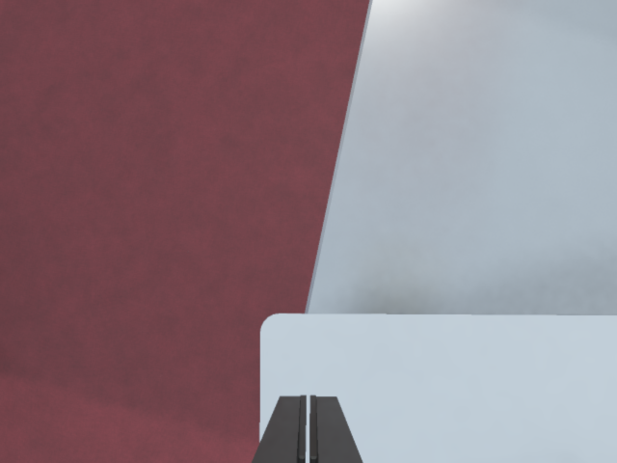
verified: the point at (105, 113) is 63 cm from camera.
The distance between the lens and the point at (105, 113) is 63 cm.
